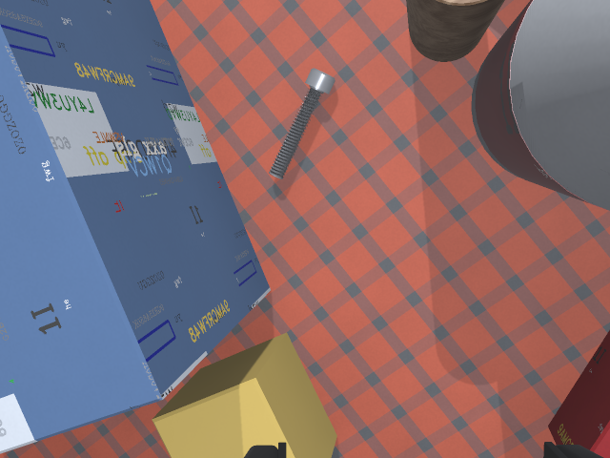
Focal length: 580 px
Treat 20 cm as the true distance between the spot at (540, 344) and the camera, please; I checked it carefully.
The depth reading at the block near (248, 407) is 18 cm.
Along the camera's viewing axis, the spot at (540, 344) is 20 cm out.
